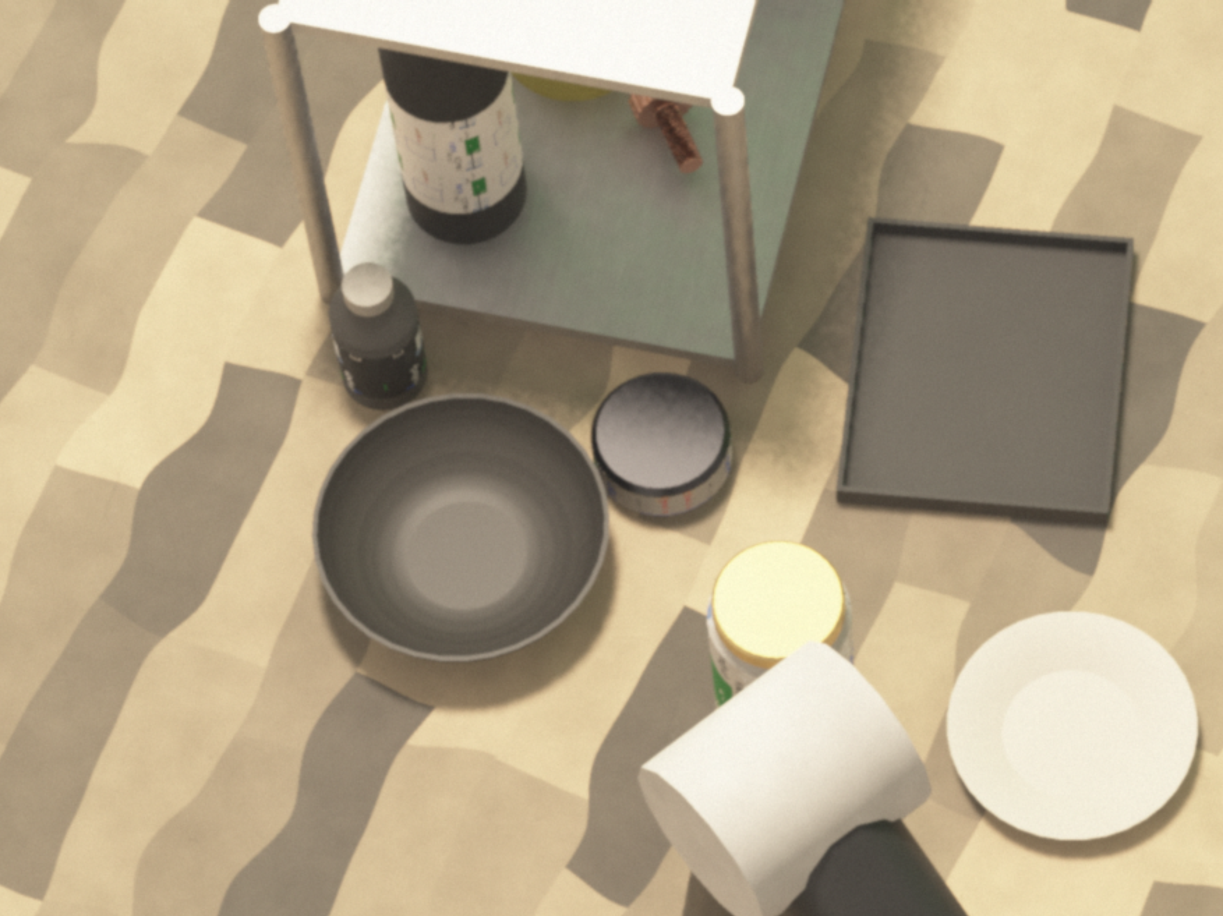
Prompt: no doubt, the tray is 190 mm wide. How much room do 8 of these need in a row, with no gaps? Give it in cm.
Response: 152 cm

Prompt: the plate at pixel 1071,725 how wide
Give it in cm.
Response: 17 cm

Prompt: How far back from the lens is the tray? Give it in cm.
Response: 405 cm

